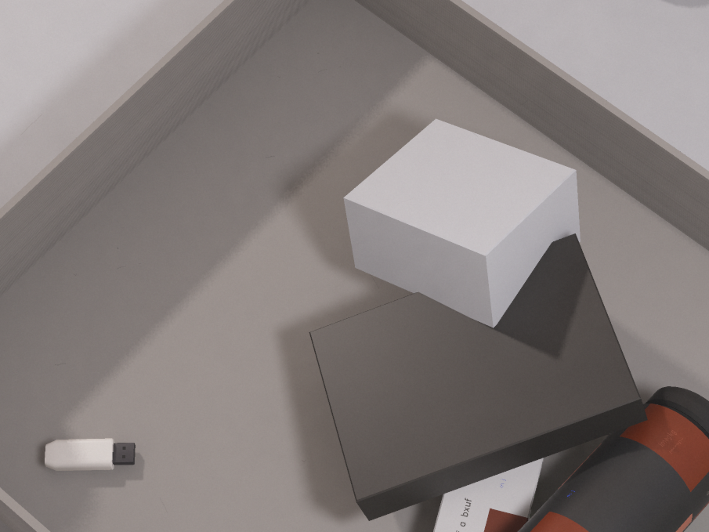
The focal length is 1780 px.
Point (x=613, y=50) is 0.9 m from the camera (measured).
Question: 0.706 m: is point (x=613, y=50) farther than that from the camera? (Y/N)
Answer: Y

